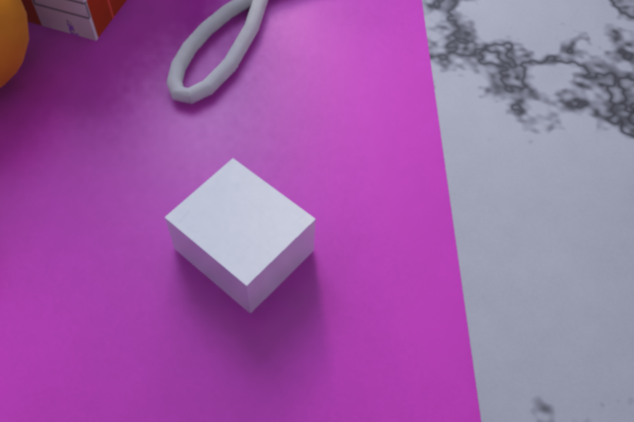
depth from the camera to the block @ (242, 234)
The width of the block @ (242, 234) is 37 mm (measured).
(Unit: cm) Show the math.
Real size ≈ 3.7 cm (given)
Edge pixels: (194, 191), (290, 273)
Size in the image = sqrt((290 - 194)^2 + (273 - 191)^2) = 126 px
Focal length ≈ 680 px
Depth = focal length * real size / size in the image = 680 * 3.7 / 126 = 20.0 cm
